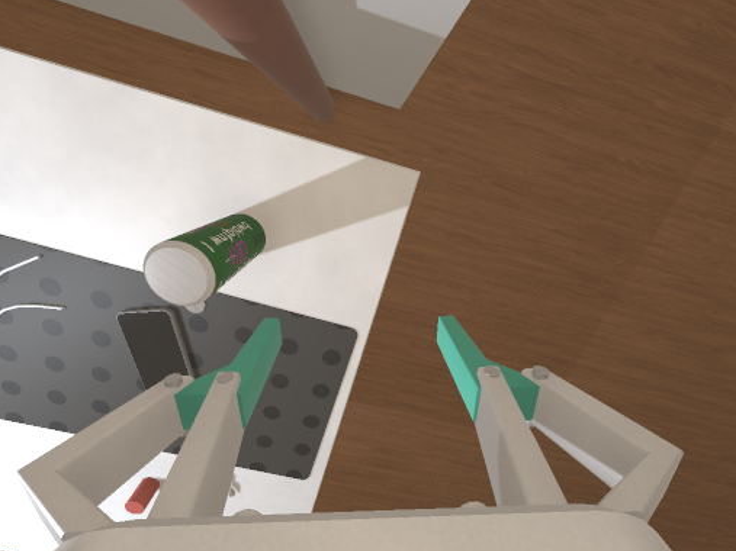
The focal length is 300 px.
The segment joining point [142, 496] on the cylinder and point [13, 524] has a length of 29 cm.
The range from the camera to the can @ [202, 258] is 22 cm.
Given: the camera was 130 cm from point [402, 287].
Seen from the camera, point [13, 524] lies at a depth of 52 cm.
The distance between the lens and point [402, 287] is 130 cm.
